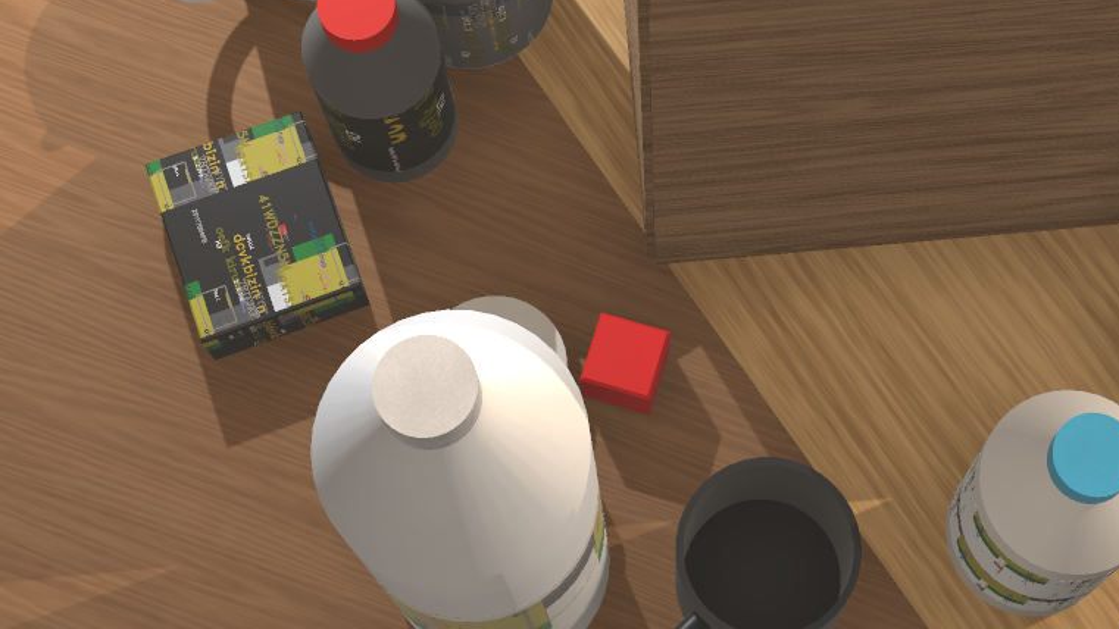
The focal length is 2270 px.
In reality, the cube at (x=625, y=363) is 3.2 cm wide.
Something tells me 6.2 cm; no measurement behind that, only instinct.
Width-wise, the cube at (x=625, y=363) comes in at 3.2 cm.
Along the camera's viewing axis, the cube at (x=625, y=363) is 93.3 cm out.
